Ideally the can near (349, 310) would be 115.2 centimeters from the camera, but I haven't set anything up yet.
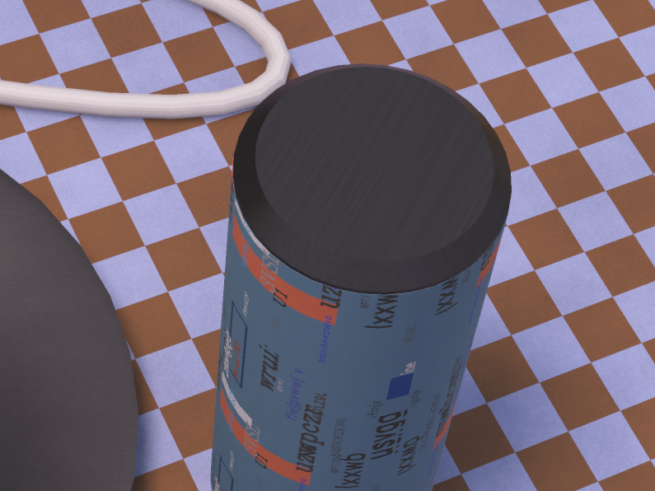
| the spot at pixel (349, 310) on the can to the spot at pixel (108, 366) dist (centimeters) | 12.7 |
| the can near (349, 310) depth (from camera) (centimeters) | 37 |
